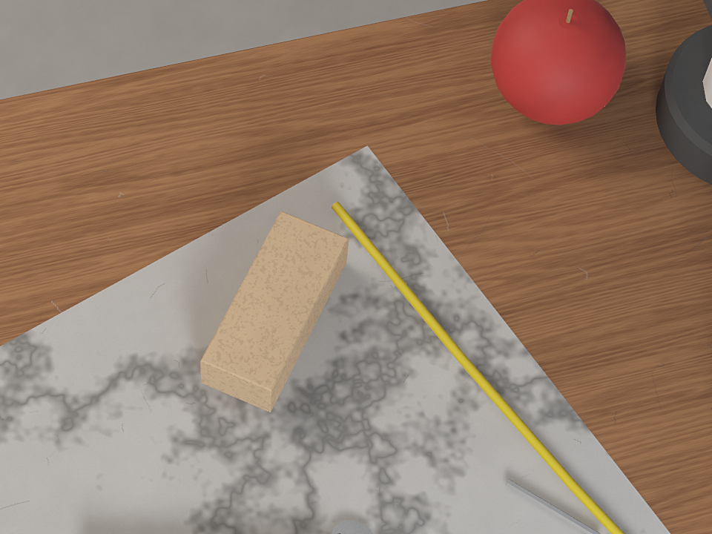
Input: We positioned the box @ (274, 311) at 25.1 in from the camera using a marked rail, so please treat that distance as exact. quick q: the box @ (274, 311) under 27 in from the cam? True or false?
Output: true
